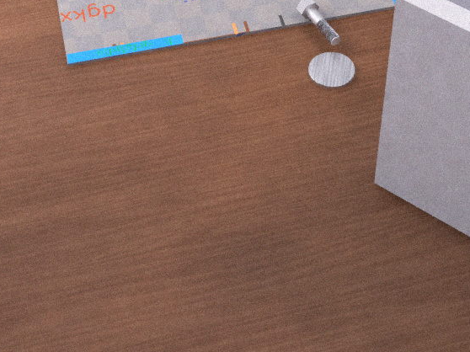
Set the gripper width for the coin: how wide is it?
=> 2.3 centimetres
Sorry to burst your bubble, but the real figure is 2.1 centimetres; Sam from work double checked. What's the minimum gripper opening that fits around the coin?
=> 2.1 centimetres
